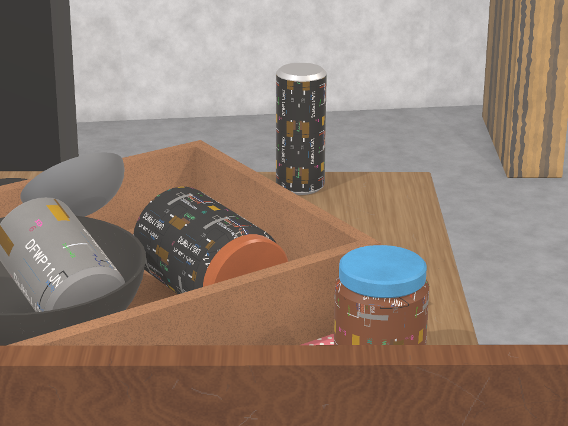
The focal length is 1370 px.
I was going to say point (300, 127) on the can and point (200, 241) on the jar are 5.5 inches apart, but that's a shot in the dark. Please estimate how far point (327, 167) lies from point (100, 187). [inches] 109.3
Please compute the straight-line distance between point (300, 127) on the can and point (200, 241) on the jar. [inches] 11.9
